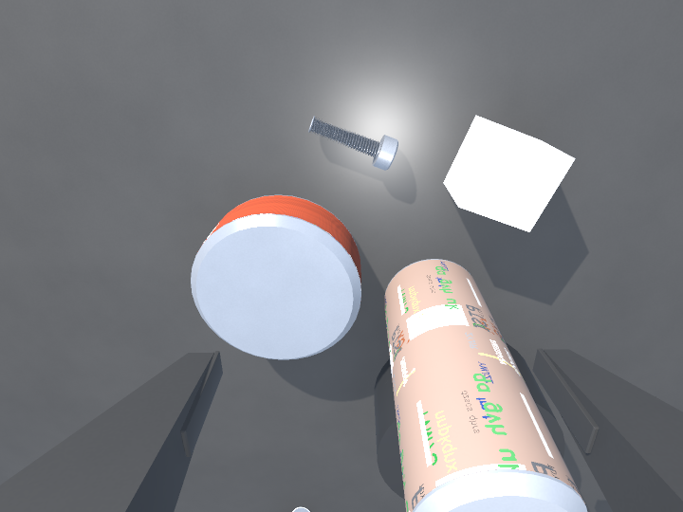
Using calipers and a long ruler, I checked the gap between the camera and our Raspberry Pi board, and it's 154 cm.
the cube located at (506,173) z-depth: 17 cm.
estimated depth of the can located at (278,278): 20 cm.
